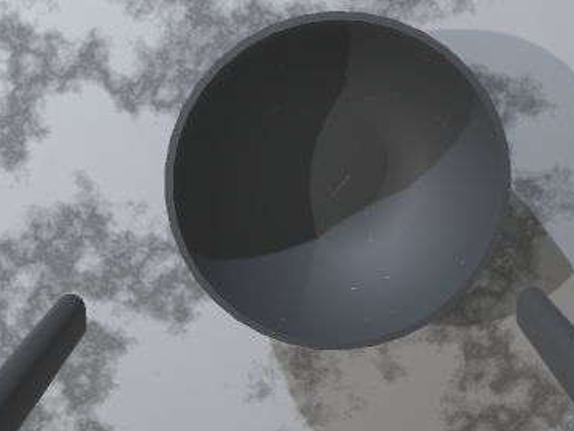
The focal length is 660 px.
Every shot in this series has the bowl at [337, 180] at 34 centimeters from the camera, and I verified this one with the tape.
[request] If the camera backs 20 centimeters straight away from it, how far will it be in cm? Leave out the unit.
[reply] 54
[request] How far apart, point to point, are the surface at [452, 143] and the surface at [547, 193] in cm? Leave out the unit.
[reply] 7
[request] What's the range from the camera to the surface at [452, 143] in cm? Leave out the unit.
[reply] 31.5
